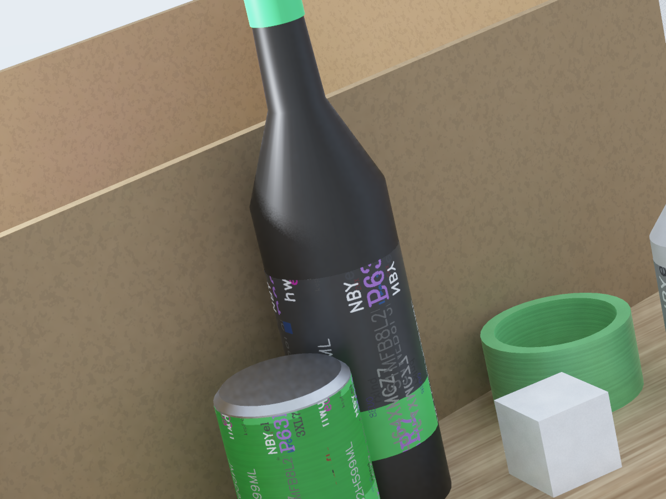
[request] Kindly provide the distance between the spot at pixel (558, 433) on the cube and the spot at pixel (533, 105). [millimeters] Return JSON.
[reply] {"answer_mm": 256}
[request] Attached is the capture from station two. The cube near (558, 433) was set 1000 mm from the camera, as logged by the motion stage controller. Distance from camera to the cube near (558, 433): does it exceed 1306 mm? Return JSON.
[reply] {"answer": false}
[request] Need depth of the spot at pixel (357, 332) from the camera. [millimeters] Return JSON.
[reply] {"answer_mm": 984}
